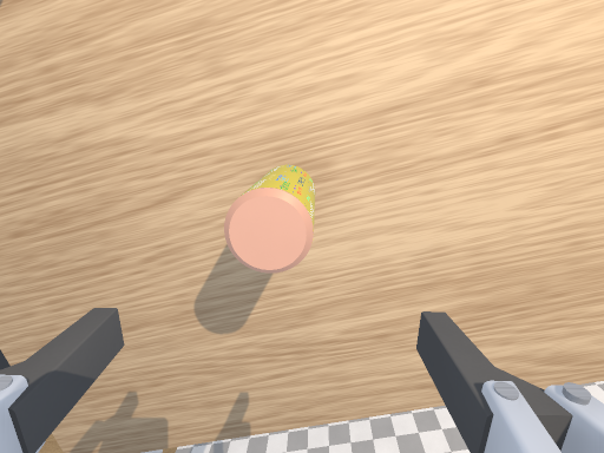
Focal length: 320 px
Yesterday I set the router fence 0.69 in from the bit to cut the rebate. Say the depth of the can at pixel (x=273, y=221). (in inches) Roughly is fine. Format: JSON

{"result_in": 7}

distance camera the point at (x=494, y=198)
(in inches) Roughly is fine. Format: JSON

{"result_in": 12}

